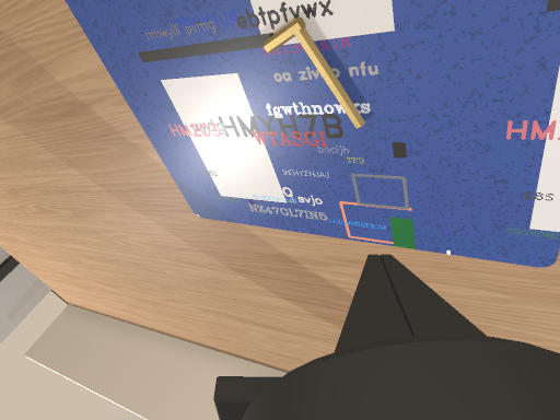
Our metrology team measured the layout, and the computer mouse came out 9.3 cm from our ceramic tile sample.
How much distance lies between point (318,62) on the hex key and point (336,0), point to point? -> Approx. 4 cm
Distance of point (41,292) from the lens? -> Approx. 149.2 cm
